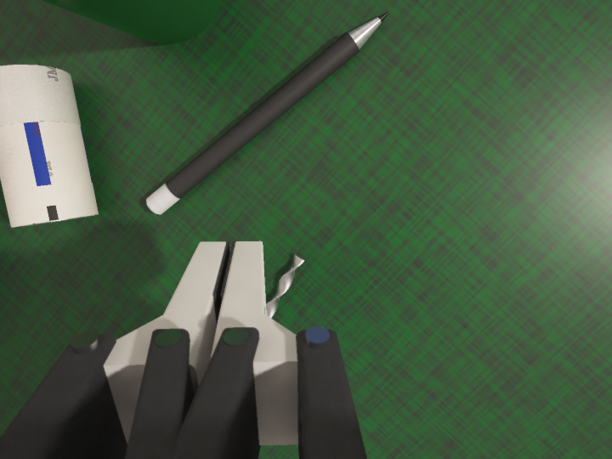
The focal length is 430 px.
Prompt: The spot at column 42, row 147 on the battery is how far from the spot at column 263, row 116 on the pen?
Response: approximately 8.7 cm

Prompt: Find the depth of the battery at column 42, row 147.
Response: approximately 16.8 cm

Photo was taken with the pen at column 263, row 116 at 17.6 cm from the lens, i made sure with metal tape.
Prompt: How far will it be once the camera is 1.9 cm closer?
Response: 15.7 cm

